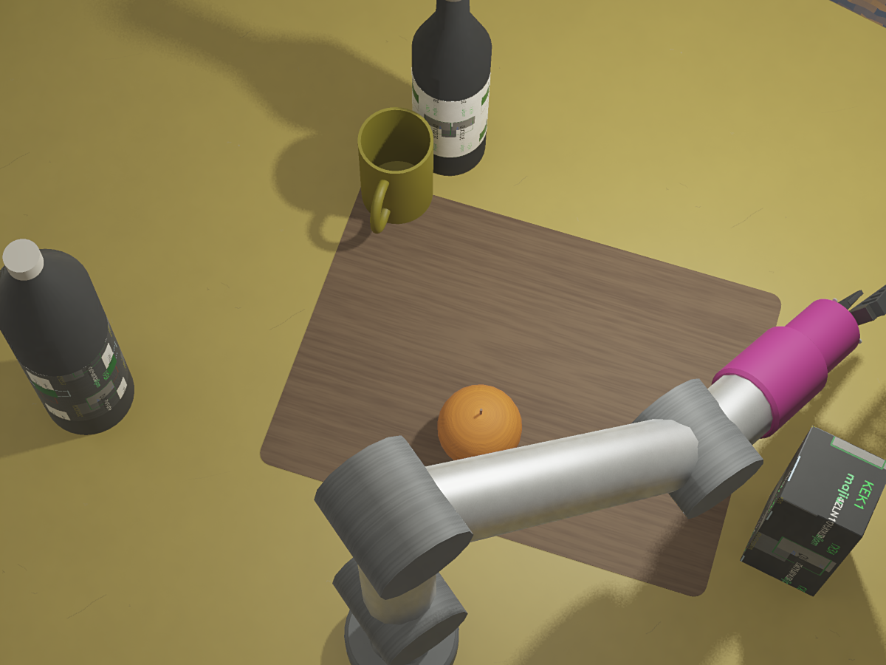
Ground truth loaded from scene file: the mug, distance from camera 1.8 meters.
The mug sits 1.8 meters from the camera.
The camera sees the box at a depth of 1.5 meters.
